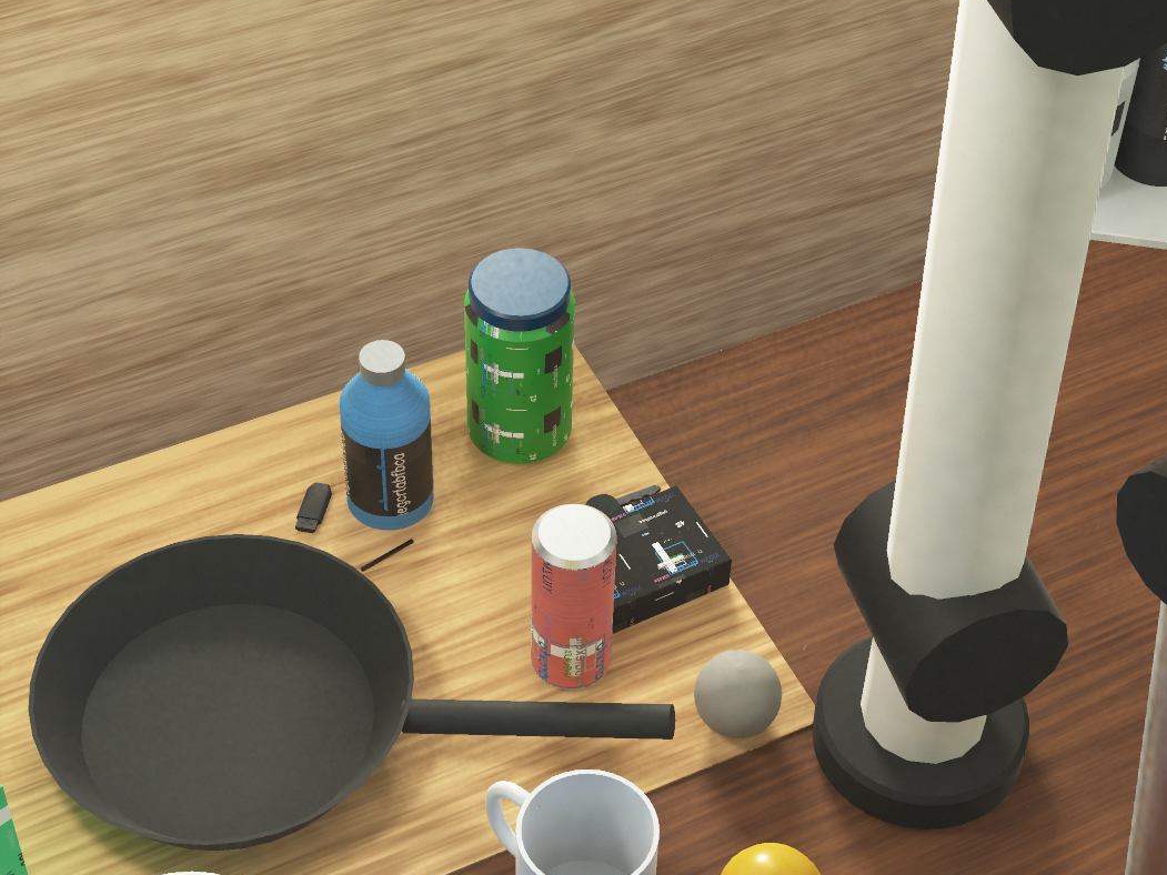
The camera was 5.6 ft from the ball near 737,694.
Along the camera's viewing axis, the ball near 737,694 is 5.6 ft out.
